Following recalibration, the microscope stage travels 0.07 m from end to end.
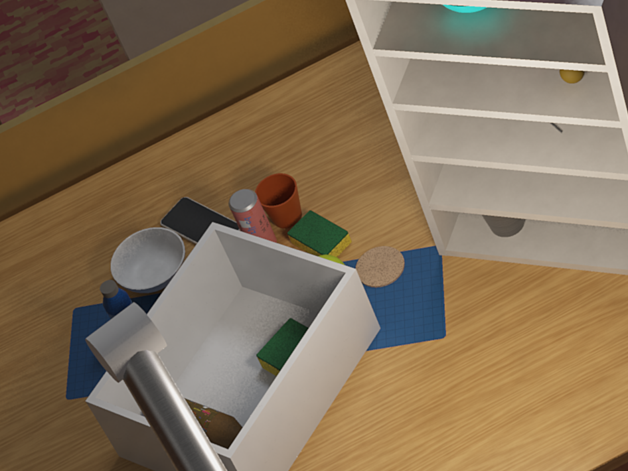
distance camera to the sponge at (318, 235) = 4 m
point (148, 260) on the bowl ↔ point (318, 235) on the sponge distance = 0.33 m
